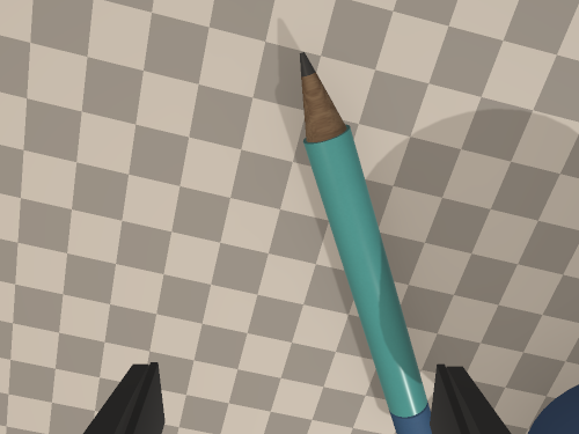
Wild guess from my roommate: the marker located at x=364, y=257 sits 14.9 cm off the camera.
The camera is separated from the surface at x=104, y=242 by 20.5 cm.
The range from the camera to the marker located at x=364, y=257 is 19.1 cm.
